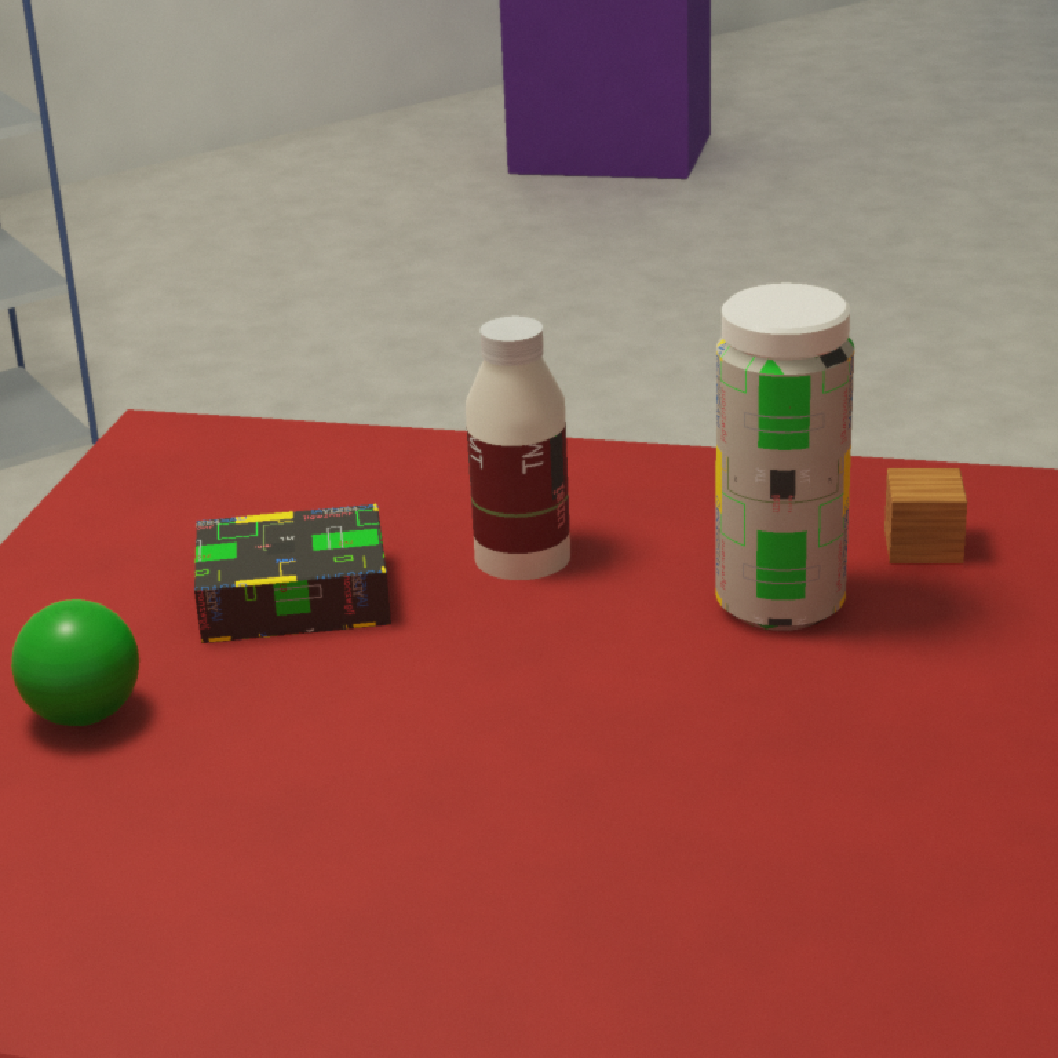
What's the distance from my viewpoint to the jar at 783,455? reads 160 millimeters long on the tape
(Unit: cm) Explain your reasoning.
Real size = 16.0 cm, as given
Endpoints: (785, 284), (785, 630)
Size in the image = 630 - 284 = 346 px
Focal length ≈ 2050 px
Distance from the camera = focal length * real size / size in the image = 2050 * 16.0 / 346 = 94.8 cm
